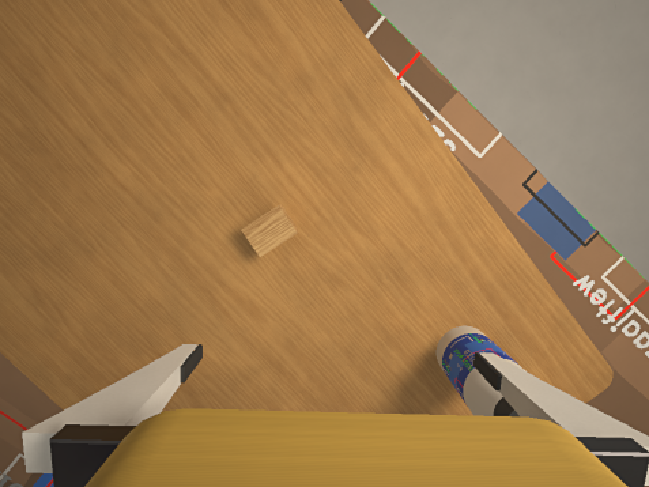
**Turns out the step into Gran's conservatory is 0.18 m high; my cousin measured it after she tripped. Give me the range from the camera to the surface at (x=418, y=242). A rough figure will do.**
The camera is 0.28 m from the surface at (x=418, y=242).

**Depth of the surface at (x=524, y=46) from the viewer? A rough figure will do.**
Its depth is about 0.86 m.

